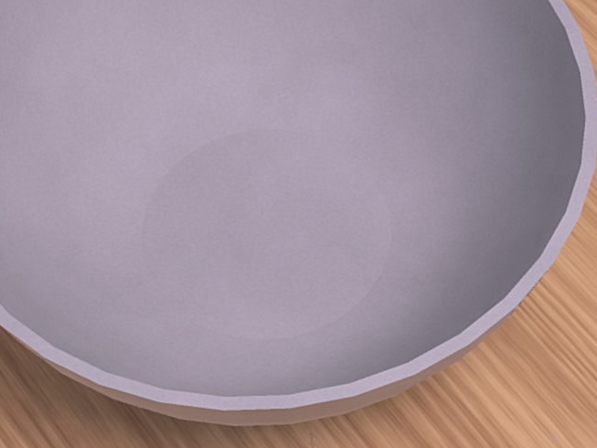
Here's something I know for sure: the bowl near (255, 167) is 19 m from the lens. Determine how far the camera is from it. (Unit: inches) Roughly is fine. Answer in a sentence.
I think there's been a mix-up: it looks like 19 inches, not 19 m.

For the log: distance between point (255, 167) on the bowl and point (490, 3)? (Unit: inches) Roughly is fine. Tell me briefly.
Approximately 3 inches.

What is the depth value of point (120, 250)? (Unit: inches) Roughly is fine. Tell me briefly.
Maybe 18 inches.

